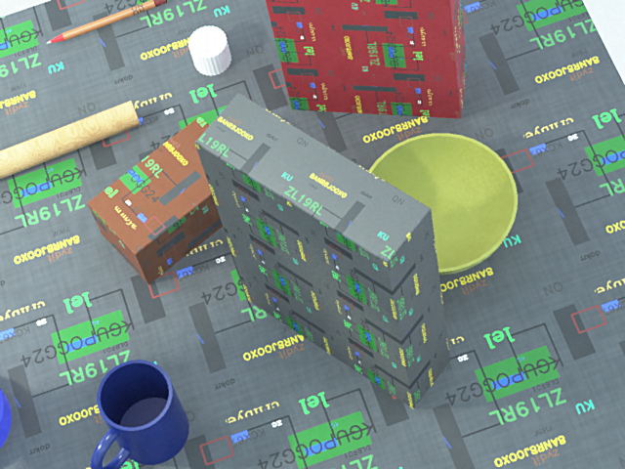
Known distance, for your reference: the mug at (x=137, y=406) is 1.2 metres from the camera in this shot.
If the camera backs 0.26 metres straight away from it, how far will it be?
1.46 metres
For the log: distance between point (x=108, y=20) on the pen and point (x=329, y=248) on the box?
0.38 metres
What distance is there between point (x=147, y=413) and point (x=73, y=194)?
0.18 metres
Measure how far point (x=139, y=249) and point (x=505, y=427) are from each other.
0.27 metres
